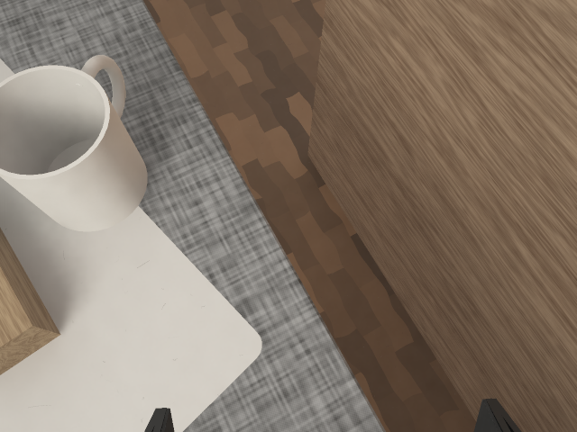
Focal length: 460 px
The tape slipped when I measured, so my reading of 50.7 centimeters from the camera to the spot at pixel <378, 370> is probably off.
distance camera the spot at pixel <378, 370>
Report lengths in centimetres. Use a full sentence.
Measured from the camera, the spot at pixel <378, 370> is 102.8 cm away.
